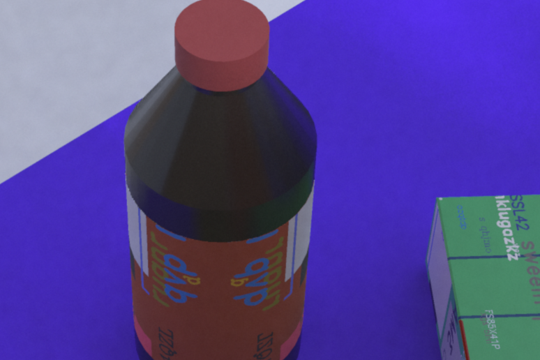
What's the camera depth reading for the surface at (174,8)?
1792 millimeters

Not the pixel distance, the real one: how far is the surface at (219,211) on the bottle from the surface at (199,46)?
56 millimeters

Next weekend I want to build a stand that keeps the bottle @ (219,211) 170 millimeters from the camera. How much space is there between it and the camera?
505 millimeters

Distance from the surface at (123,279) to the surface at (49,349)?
44 millimeters

